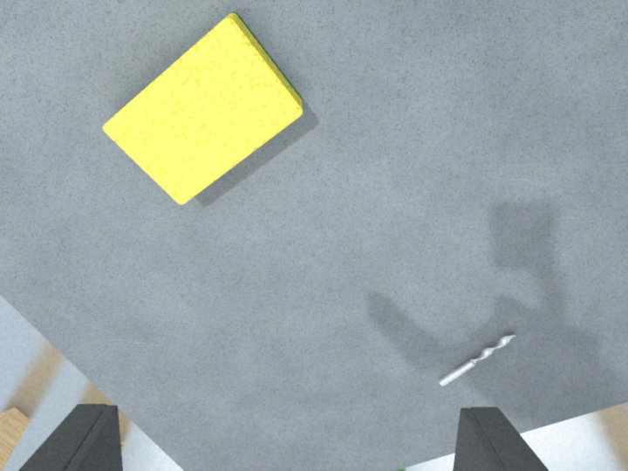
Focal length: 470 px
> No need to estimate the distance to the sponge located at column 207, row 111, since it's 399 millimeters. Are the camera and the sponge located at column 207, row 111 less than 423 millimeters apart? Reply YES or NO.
YES.
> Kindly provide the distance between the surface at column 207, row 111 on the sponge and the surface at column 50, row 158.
181 millimeters.
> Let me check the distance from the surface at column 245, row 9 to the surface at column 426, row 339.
432 millimeters.
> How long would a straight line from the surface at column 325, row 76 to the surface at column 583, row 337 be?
472 millimeters.
